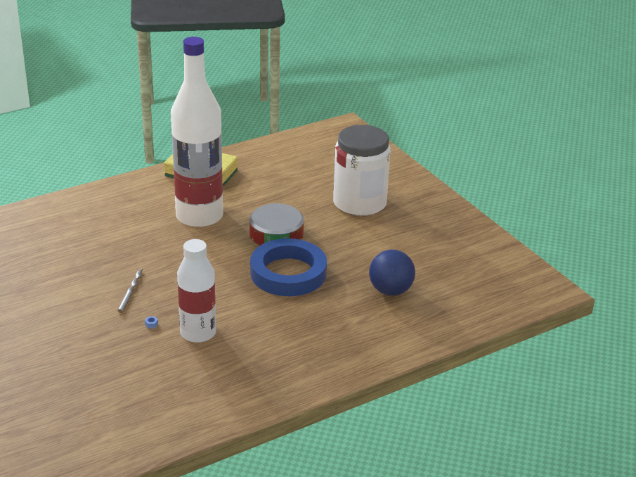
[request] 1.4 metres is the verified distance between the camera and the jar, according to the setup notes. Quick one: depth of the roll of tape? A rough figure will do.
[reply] 1.3 metres
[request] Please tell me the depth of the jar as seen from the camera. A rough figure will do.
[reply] 1.4 metres
